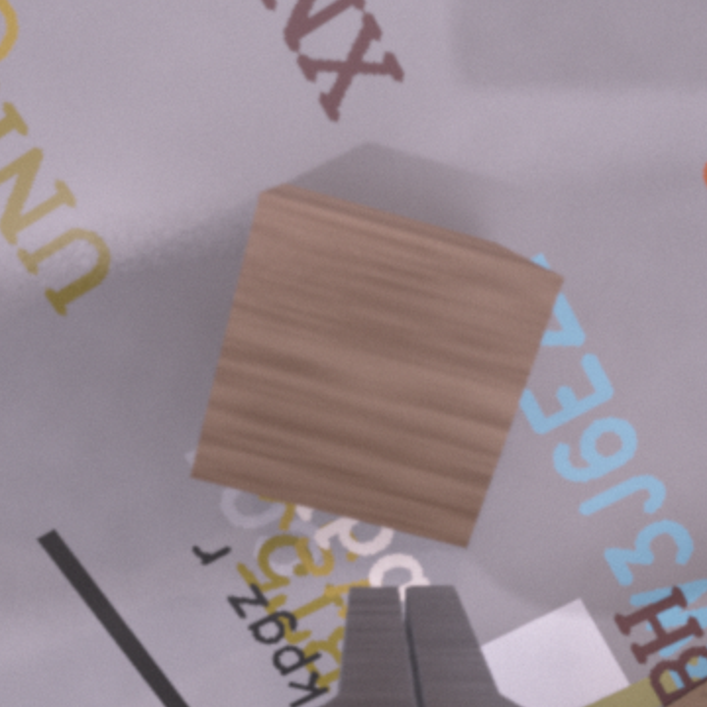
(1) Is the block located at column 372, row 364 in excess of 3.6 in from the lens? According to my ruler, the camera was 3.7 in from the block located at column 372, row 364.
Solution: yes
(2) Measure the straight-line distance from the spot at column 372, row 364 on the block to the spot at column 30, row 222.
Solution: 3 in
